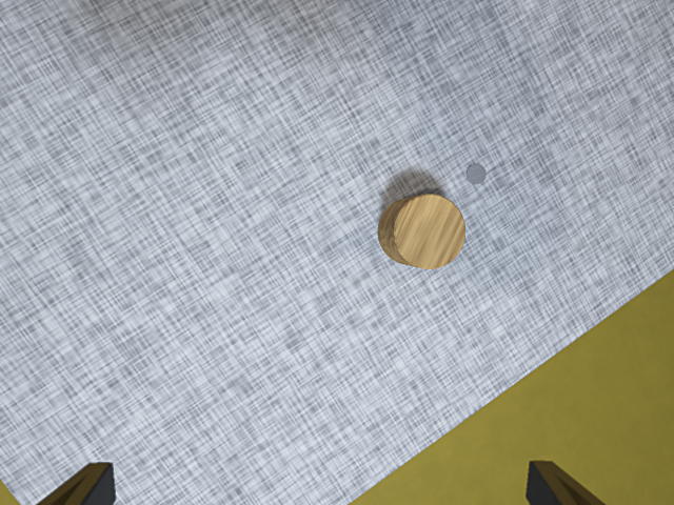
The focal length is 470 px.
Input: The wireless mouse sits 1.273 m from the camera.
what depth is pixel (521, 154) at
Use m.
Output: 0.433 m
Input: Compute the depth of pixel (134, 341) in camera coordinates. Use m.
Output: 0.379 m
